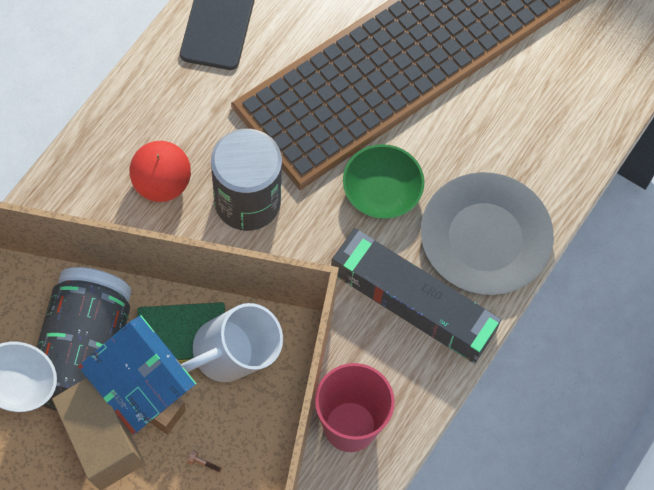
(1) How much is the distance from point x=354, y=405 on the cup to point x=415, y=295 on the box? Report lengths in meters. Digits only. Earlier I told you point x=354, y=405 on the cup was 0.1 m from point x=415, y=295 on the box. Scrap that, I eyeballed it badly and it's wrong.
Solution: 0.13
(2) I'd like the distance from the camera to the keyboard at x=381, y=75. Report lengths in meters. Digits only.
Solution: 1.74
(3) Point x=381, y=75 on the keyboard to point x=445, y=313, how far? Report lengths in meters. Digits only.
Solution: 0.3
